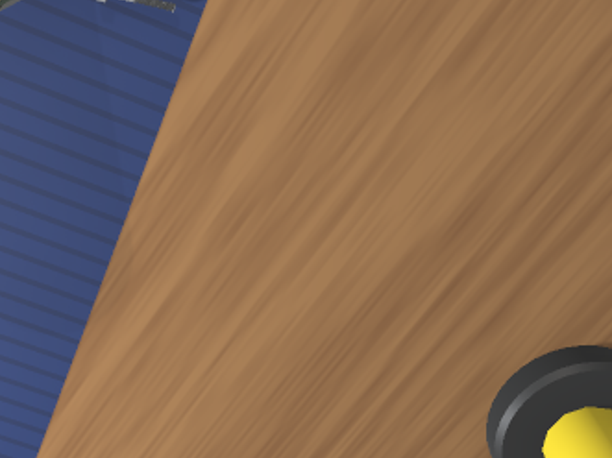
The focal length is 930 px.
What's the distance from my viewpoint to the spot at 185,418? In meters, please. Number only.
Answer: 0.47
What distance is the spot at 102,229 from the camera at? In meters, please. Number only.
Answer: 0.43
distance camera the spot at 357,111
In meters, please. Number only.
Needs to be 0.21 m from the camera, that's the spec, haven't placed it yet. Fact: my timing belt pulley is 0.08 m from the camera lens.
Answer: 0.42
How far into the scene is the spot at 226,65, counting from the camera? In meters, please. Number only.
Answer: 0.41
